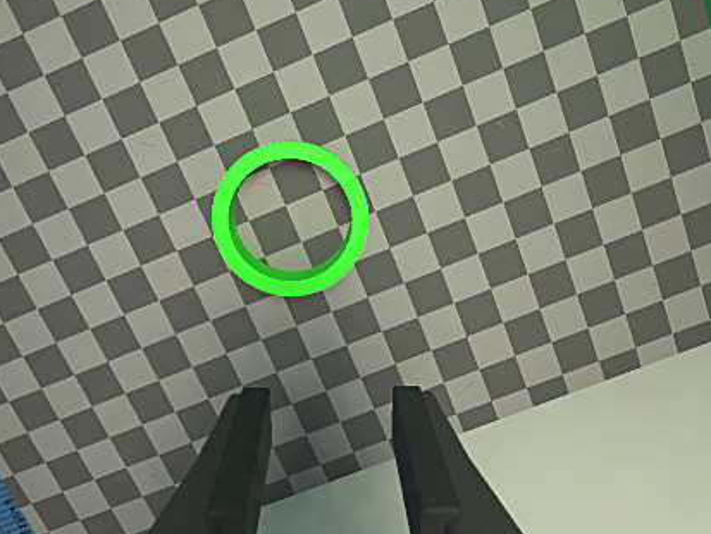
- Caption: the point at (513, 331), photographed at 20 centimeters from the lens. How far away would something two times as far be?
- 40 centimeters
